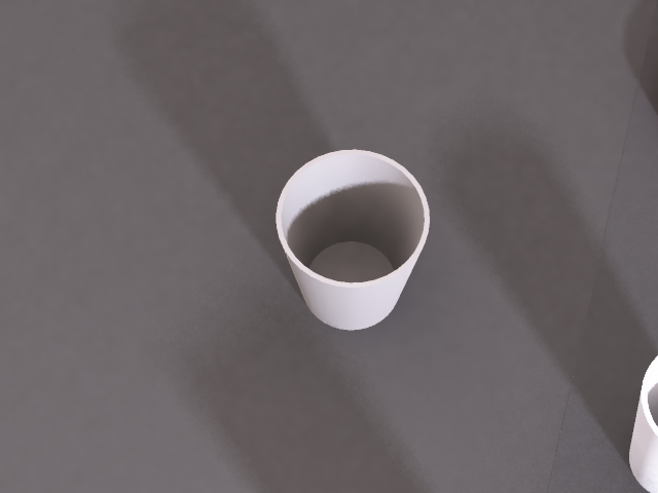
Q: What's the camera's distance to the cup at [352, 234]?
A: 1042 mm
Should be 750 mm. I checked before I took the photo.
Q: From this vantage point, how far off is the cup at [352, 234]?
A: 750 mm
